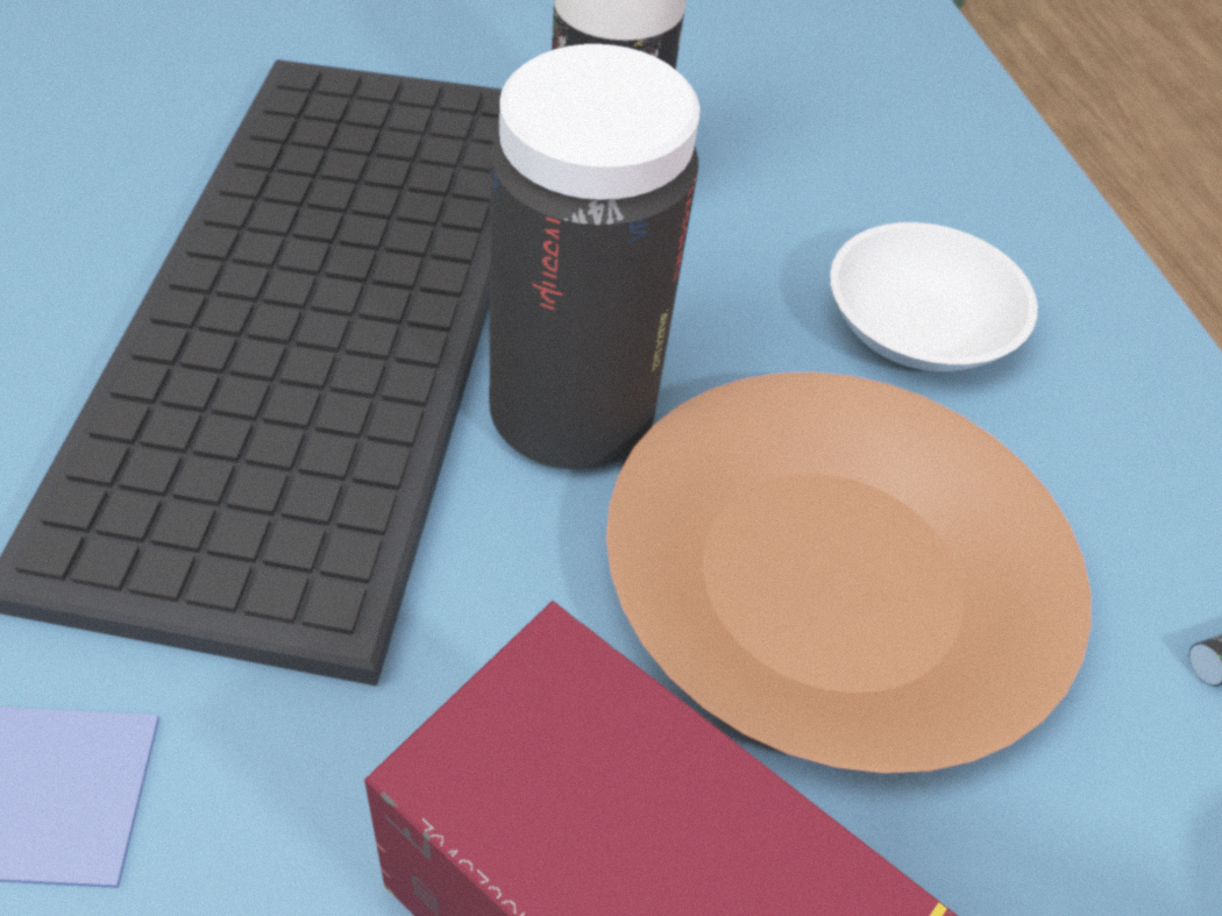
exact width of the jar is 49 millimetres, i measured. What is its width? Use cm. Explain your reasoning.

Actual span = 4.9 cm (as stated)
There's nothing to calculate: the width is 4.9 cm.
